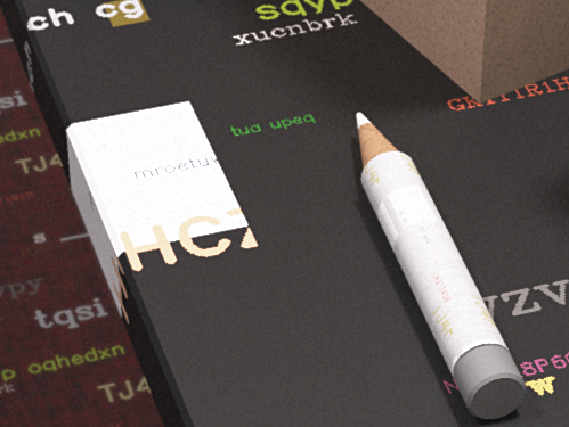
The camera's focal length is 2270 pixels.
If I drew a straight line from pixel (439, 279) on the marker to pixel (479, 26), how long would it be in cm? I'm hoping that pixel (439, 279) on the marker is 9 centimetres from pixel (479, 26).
11.6 centimetres.
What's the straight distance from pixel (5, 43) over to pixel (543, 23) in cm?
126 centimetres.
